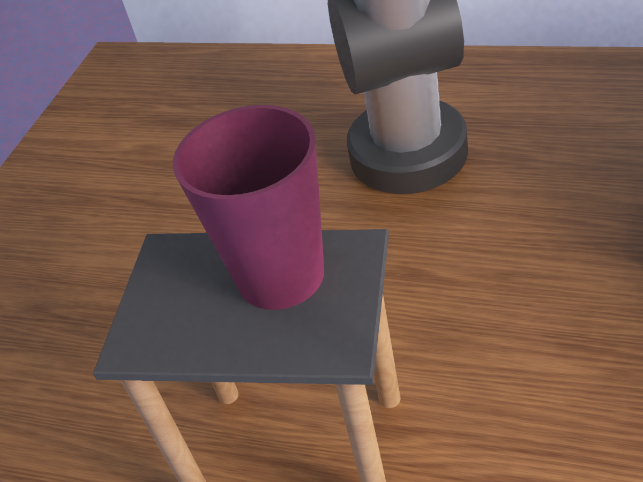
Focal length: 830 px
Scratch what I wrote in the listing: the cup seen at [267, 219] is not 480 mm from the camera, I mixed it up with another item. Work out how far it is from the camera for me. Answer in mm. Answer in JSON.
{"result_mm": 429}
